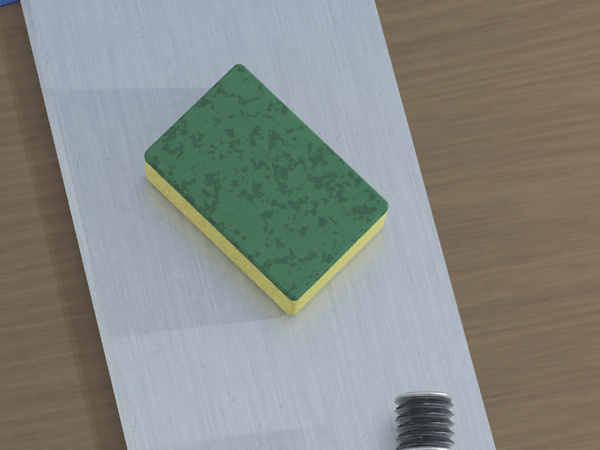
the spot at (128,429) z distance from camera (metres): 1.5
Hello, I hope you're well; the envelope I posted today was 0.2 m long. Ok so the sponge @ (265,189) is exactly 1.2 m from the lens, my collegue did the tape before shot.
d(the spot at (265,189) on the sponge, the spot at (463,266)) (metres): 0.3
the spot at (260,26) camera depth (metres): 1.3
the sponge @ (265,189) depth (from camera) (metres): 1.2
